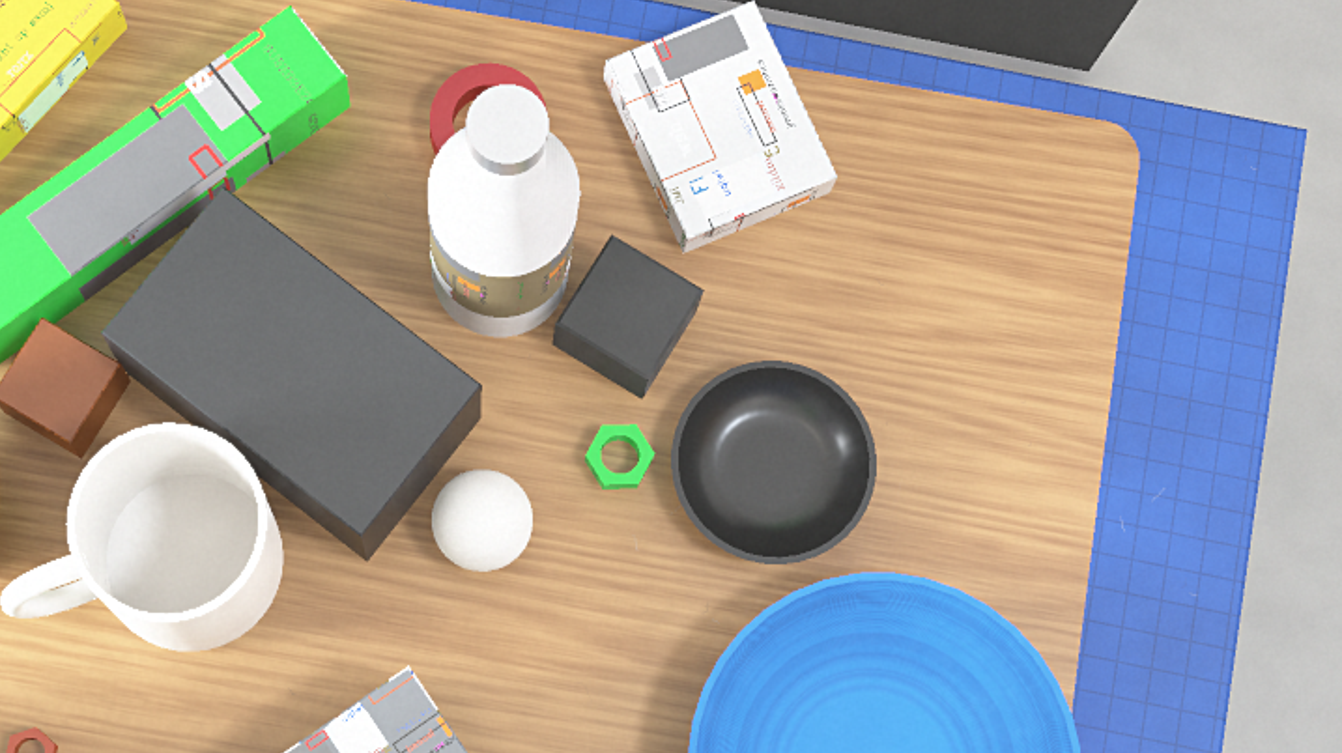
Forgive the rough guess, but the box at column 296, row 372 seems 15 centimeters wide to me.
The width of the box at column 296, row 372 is 8 centimeters.
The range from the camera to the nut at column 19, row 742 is 122 centimeters.
